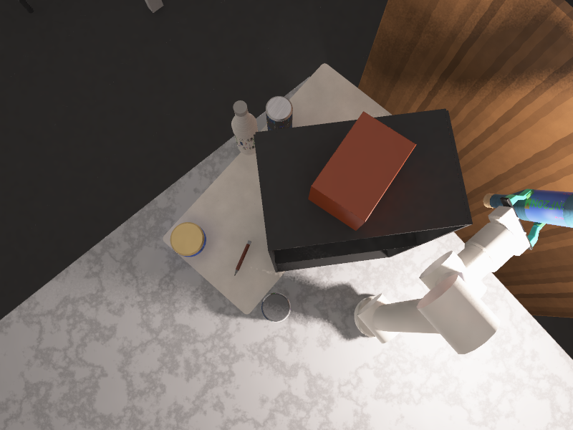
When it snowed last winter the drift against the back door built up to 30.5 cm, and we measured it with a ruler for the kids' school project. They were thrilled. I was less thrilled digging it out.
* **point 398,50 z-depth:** 130.5 cm
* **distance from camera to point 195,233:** 108.6 cm
